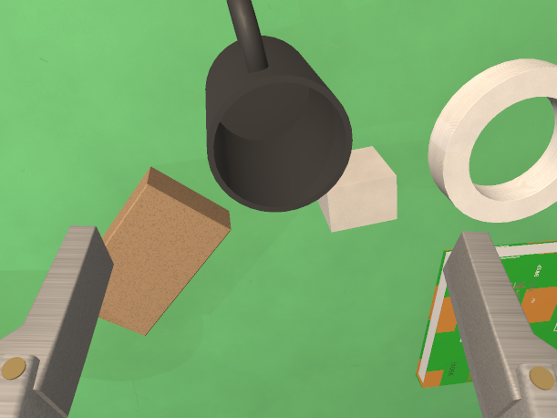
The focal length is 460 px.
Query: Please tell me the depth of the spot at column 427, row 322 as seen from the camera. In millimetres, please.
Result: approximately 417 mm
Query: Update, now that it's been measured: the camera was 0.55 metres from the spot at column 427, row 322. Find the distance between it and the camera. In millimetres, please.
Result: 550 mm
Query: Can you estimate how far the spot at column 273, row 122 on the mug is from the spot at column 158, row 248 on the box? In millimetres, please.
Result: approximately 148 mm
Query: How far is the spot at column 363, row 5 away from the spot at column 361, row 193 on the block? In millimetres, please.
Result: approximately 145 mm
